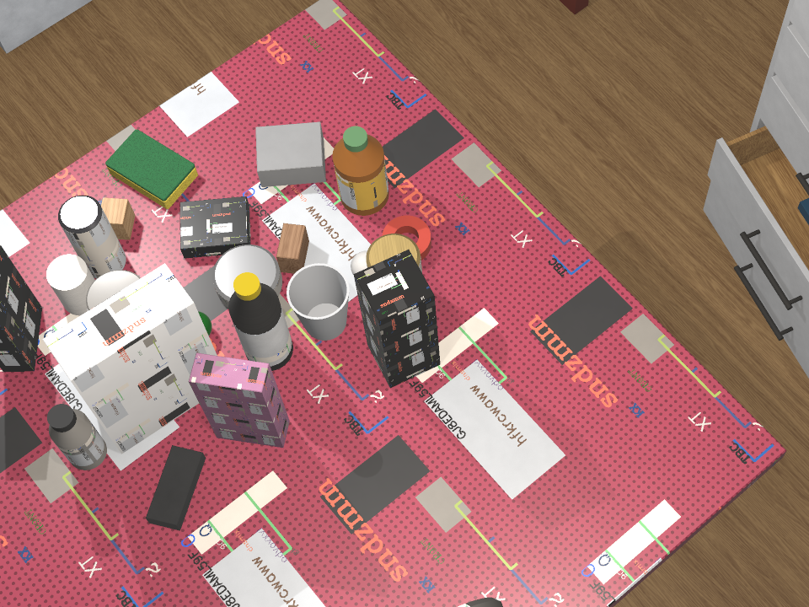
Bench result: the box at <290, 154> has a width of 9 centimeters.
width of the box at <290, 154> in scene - 9 centimeters
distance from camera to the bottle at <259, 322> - 169 centimeters
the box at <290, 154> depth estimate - 190 centimeters
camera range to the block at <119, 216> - 185 centimeters
